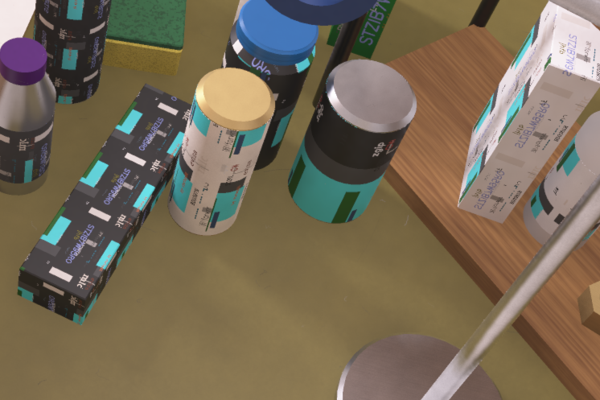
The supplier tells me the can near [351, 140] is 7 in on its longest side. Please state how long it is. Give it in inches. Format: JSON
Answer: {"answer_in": 7}
